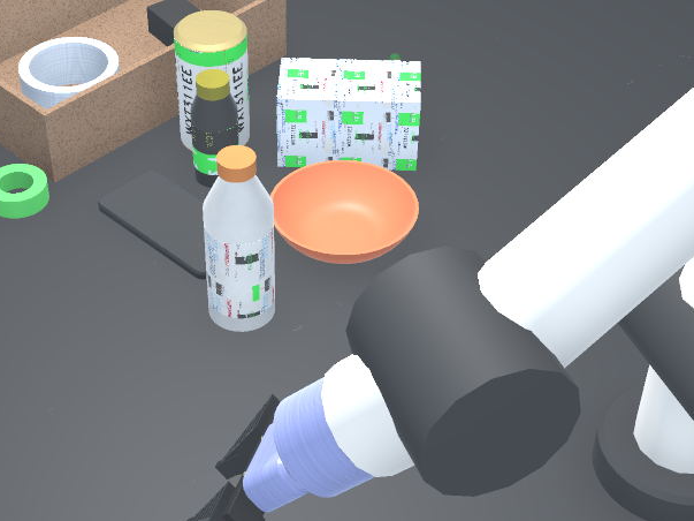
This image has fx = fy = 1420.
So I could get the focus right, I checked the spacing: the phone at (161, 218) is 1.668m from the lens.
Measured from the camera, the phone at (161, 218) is 1.668m away.
